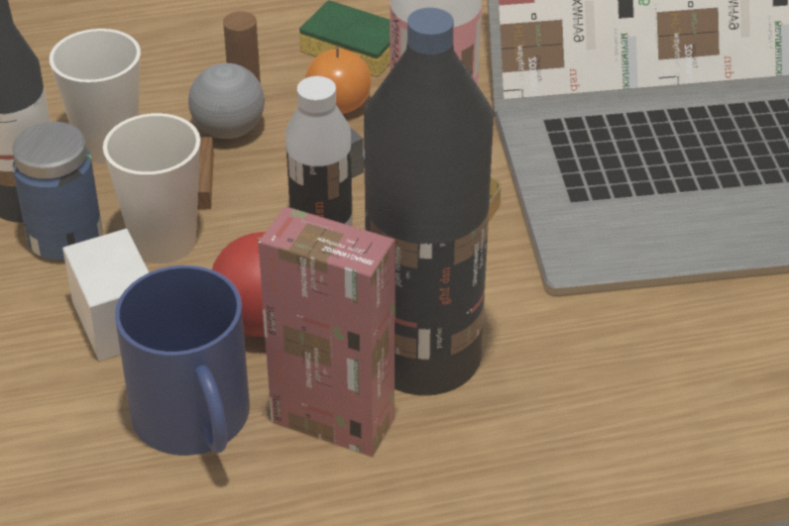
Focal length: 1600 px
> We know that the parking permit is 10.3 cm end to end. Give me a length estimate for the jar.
9.9 cm
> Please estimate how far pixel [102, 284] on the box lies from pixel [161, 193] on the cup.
8.8 cm
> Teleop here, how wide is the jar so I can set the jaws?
5.9 cm
